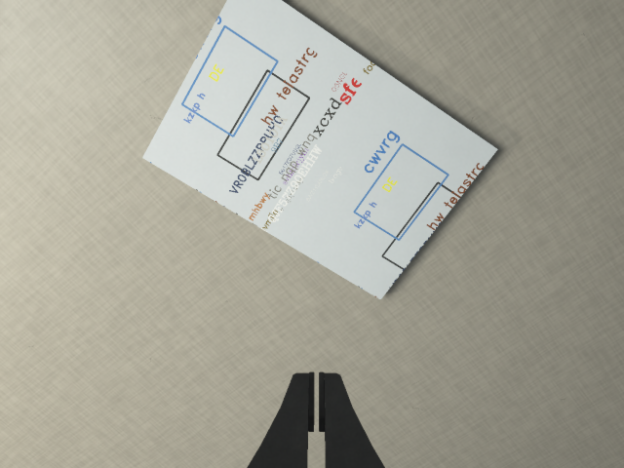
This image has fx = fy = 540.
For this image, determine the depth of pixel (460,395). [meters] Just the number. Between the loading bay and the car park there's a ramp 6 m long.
0.477
